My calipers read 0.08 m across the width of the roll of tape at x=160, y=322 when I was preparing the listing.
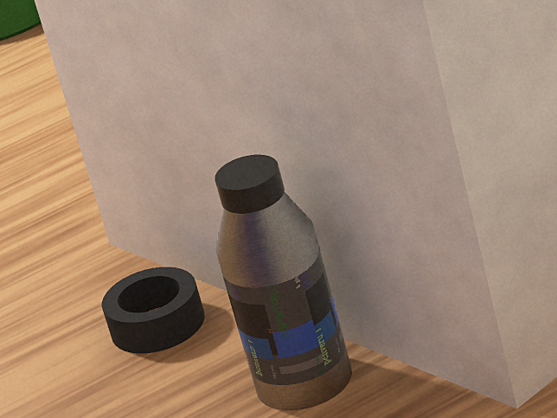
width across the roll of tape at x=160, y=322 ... 0.08 m
